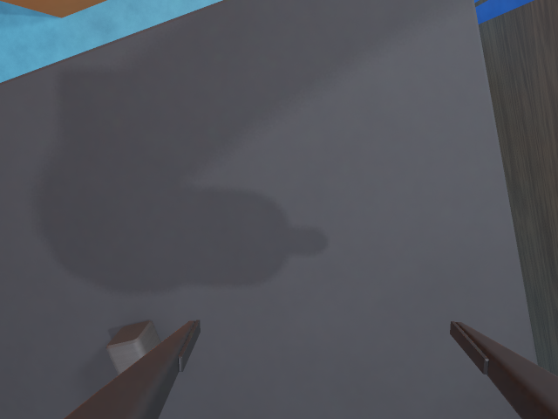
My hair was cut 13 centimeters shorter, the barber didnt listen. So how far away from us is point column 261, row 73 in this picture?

around 24.9 centimeters

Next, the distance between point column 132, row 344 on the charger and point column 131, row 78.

around 17.3 centimeters

